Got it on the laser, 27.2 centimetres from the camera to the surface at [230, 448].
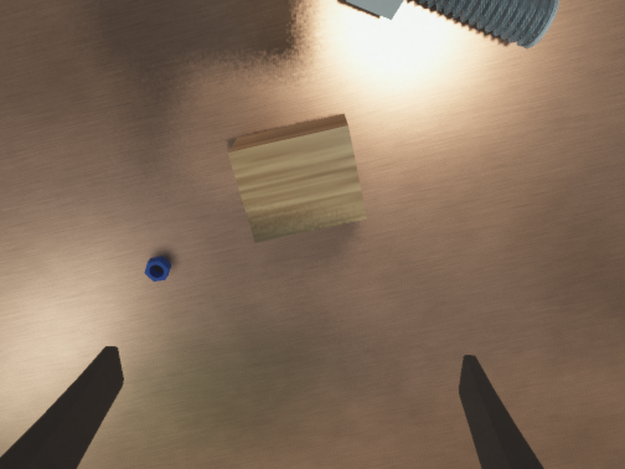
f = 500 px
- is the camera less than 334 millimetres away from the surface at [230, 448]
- yes
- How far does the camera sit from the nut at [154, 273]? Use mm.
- 228 millimetres
